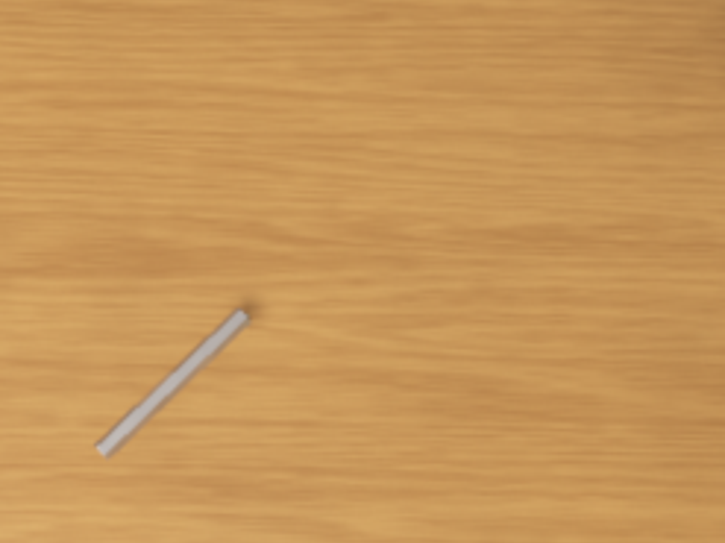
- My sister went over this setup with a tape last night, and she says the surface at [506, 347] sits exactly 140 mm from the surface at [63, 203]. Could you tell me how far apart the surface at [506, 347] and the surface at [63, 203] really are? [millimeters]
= 140
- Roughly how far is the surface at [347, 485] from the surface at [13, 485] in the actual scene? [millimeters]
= 96
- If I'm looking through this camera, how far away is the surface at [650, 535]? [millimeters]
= 368
